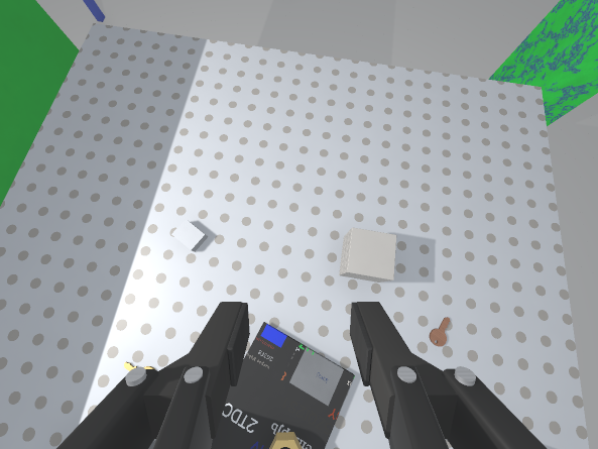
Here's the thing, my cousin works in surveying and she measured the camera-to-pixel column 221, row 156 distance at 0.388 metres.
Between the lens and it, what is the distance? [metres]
The camera sees pixel column 221, row 156 at a depth of 0.388 metres.
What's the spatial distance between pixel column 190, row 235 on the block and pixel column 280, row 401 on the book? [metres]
A straight line from pixel column 190, row 235 on the block to pixel column 280, row 401 on the book would be 0.226 metres long.
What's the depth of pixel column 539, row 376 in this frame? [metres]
The distance between the lens and pixel column 539, row 376 is 0.323 metres.
